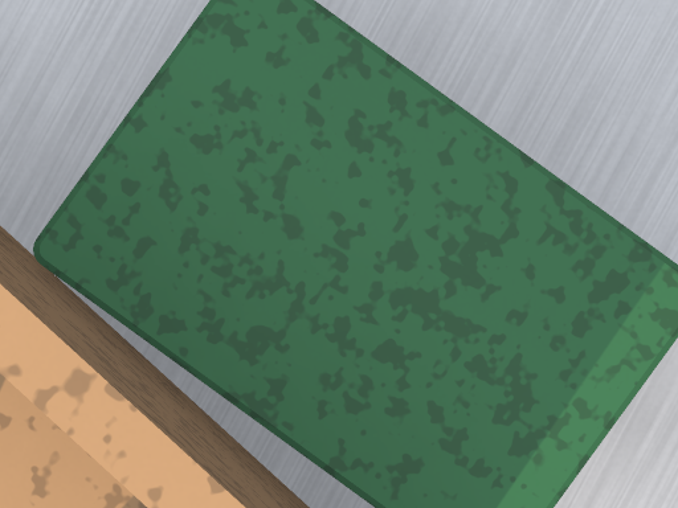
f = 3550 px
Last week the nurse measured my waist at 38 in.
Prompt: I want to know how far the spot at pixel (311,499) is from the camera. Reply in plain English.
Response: The spot at pixel (311,499) sits about 22.2 in away.

